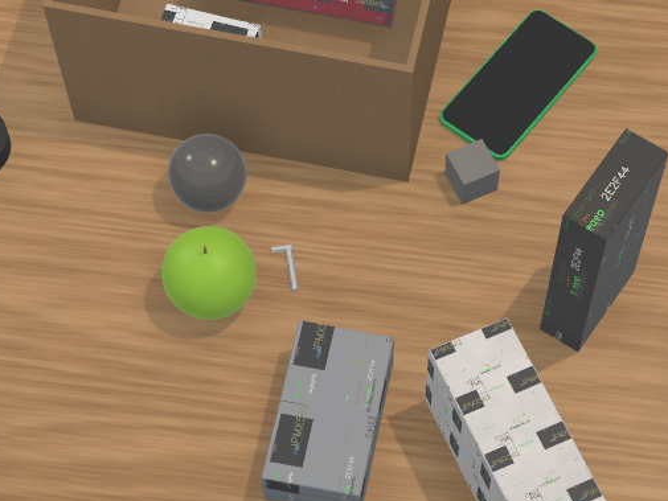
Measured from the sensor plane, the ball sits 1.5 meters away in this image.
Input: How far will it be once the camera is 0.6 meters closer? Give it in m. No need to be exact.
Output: Going by the figure you gave, it's 0.9 meters.
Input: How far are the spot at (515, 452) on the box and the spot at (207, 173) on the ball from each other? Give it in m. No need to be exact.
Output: I get 0.4 meters.
